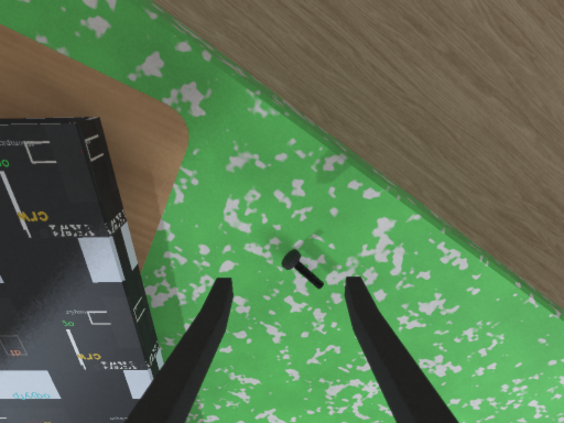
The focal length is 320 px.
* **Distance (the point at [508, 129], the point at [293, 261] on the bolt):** 1157 millimeters.
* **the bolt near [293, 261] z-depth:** 136 millimeters.
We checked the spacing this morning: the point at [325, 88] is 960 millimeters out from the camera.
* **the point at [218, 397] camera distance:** 188 millimeters.
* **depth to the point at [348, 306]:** 110 millimeters.
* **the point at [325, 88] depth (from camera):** 960 millimeters.
